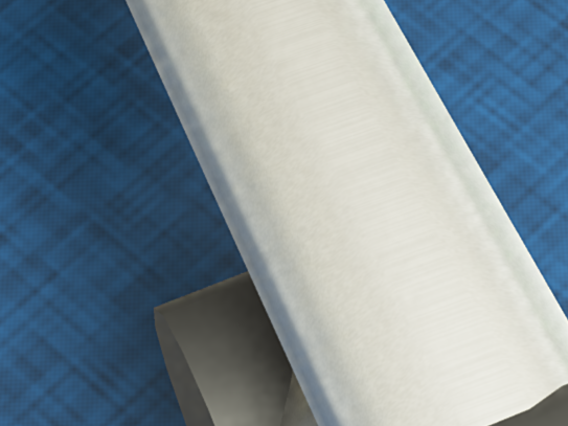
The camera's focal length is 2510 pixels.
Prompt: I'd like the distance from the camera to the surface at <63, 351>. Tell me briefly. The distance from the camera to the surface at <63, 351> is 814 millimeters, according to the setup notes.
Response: 814 millimeters, as you mentioned.

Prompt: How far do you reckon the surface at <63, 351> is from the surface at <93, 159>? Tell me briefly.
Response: Straight line: 73 millimeters.

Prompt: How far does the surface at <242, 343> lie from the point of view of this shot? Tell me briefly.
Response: 573 millimeters.

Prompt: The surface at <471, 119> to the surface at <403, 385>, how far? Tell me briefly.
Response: 378 millimeters

